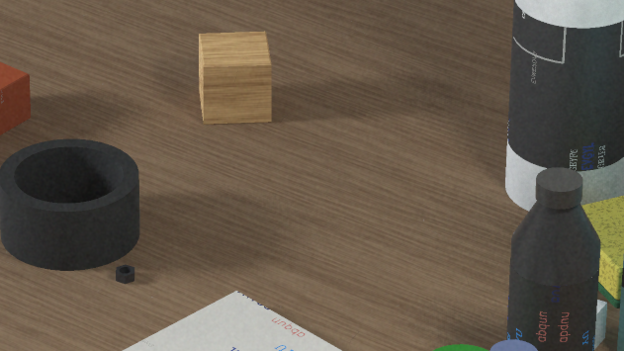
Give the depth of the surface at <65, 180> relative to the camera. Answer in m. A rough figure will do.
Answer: 2.5 m
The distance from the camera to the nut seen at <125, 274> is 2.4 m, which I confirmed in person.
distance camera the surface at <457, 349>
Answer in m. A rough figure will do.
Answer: 2.3 m
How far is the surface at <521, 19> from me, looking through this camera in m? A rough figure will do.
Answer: 2.4 m
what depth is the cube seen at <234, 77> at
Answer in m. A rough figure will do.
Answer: 2.6 m
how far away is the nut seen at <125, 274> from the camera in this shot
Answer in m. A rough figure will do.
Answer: 2.4 m
